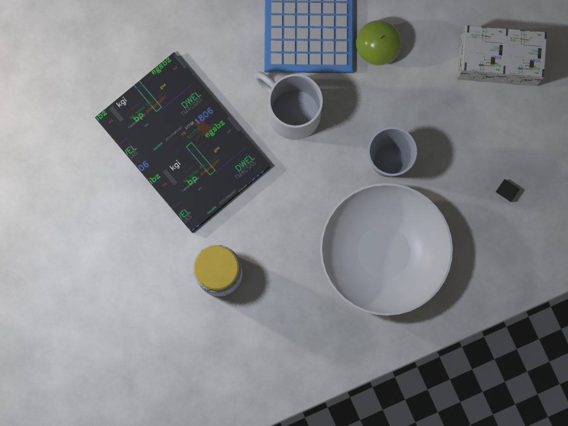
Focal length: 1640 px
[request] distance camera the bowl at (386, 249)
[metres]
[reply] 2.39
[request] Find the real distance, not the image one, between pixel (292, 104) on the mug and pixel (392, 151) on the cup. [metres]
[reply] 0.16
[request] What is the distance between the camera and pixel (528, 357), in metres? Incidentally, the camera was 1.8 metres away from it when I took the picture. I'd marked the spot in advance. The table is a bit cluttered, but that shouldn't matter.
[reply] 1.8
